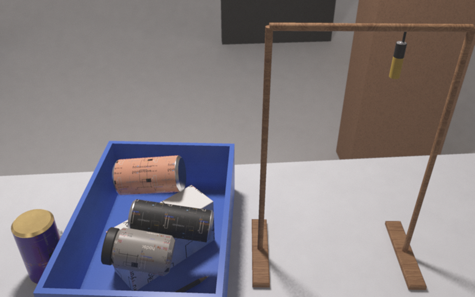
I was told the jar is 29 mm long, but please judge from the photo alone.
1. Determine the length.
101 mm
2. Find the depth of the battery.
610 mm
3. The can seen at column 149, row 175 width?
64 mm
